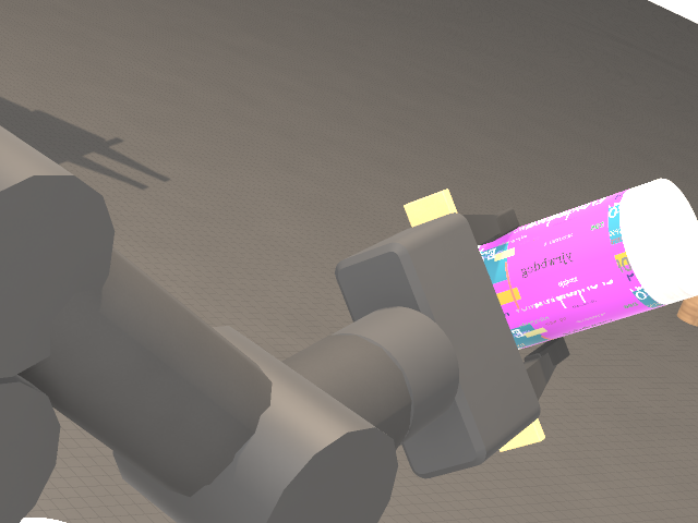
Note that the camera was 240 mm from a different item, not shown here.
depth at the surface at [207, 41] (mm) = 2078
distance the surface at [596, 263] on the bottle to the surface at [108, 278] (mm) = 297
